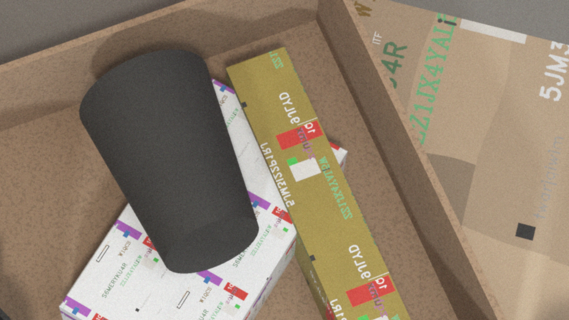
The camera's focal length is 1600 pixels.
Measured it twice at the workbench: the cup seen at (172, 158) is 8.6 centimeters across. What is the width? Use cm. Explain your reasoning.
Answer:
Physical size = 8.6 cm (as stated)
There's nothing to calculate: the width is 8.6 cm.
